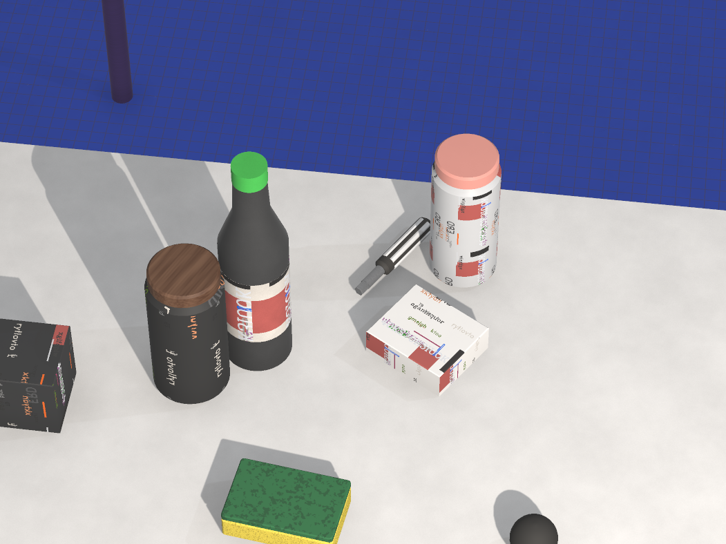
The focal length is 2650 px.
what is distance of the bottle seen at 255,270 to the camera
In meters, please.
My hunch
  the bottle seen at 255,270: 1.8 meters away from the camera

The depth is 2.2 meters.

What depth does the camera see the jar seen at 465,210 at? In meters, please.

2.3 meters, roughly.

